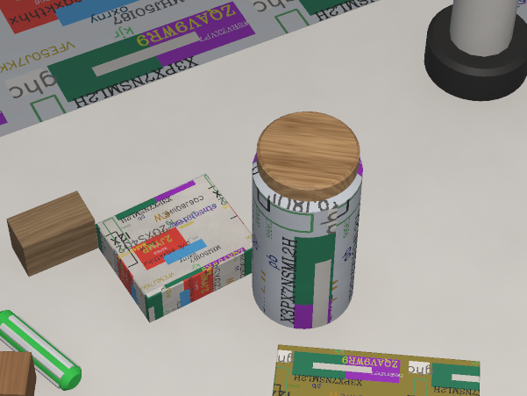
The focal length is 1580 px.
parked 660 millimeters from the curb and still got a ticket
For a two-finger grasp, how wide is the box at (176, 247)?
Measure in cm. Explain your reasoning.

Depth ≈ 107.8 cm
Opposite edges: (118, 275), (237, 217)
Apparent size = √((237 - 118)² + (275 - 217)²) = 132 px
True size = depth × apparent size / focal length = 107.8 × 132 / 1580 = 9.0 cm
